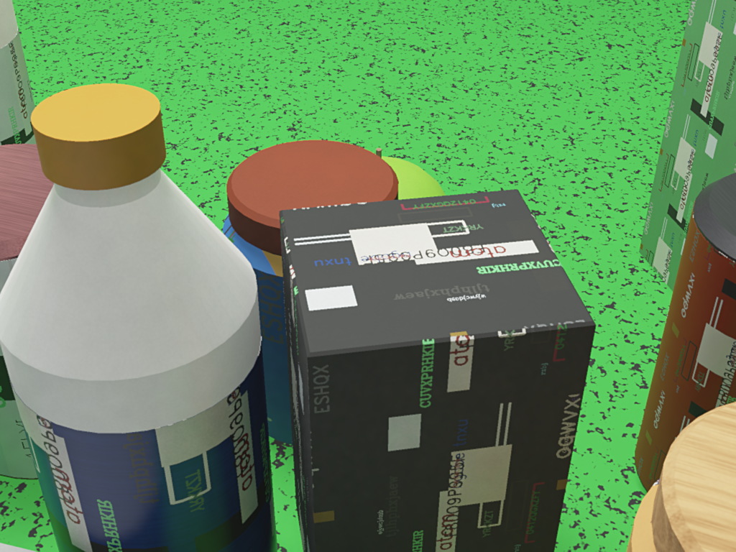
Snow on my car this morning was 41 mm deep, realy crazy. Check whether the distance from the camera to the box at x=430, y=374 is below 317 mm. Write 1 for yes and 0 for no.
1
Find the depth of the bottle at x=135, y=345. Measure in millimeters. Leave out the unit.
237
